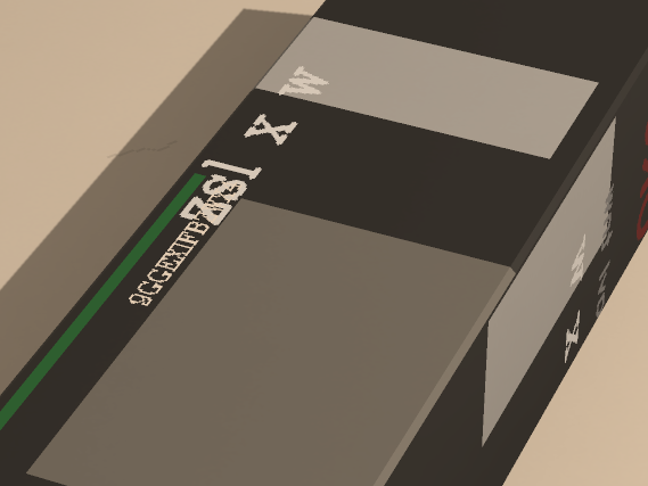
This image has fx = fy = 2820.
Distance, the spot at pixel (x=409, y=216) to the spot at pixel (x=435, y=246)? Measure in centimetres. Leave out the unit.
0.7
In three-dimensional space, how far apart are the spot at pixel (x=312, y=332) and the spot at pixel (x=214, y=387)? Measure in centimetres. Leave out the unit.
1.6
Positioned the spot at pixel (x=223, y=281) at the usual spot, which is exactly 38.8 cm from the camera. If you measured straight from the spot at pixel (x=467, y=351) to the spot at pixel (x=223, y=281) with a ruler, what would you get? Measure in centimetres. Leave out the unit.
3.6
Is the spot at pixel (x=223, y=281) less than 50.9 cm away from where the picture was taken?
yes
